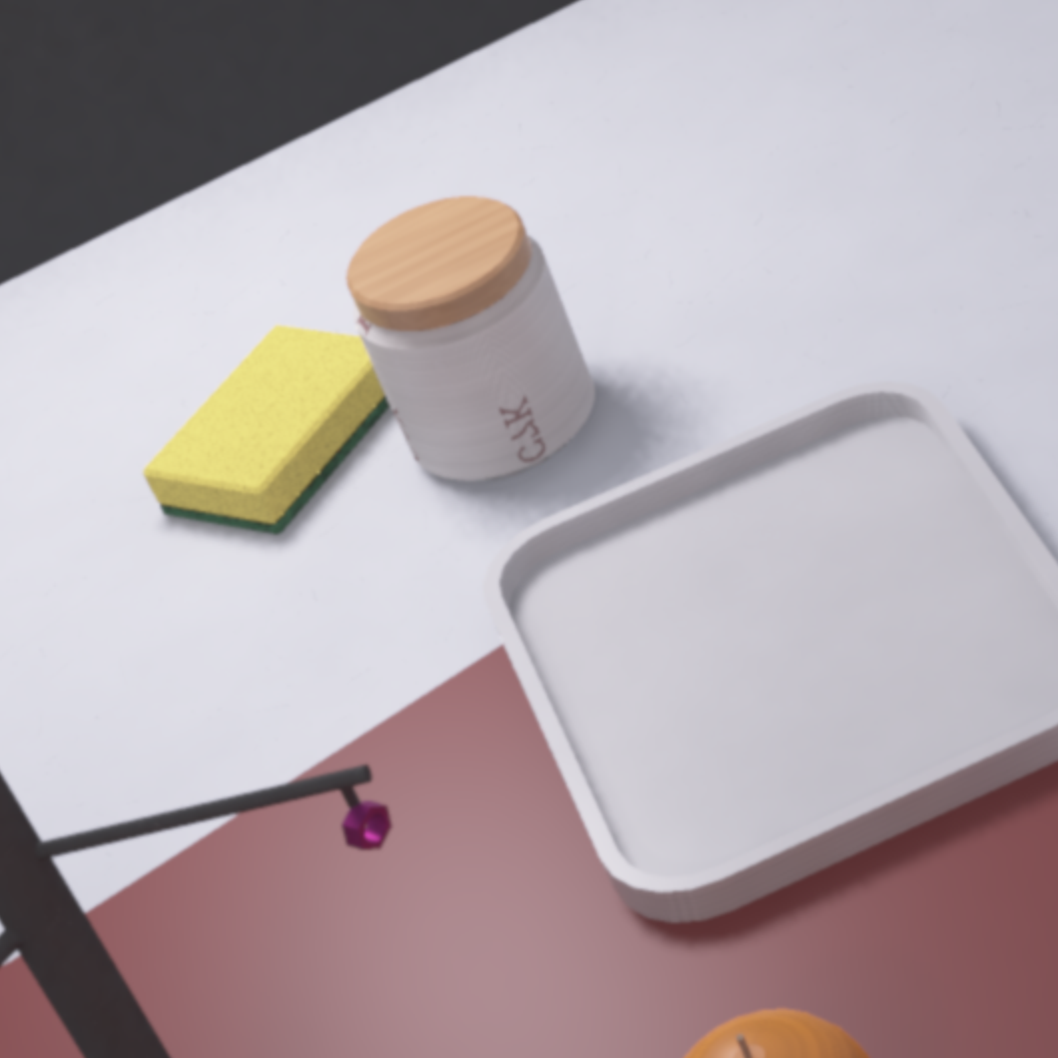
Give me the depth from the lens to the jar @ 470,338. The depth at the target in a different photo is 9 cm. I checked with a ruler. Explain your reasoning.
Physical size ≈ 8.3 cm
Edges: (379, 377), (561, 299)
Size in the image = √((561 − 379)² + (377 − 299)²) = 198 px
Focal length ≈ 3130 px
Depth = focal length × physical size ÷ size in the image = 3130 × 8.3 ÷ 198 = 131.2 cm
